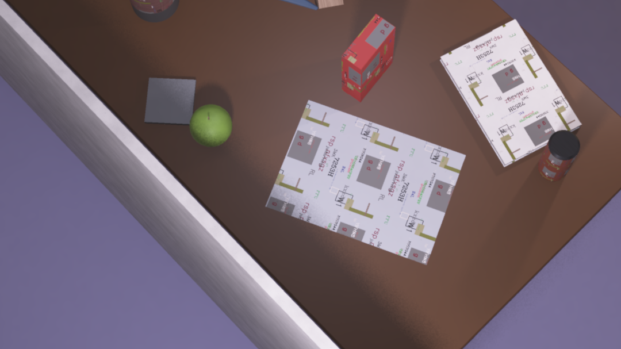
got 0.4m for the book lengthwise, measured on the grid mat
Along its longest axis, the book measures 0.4m.
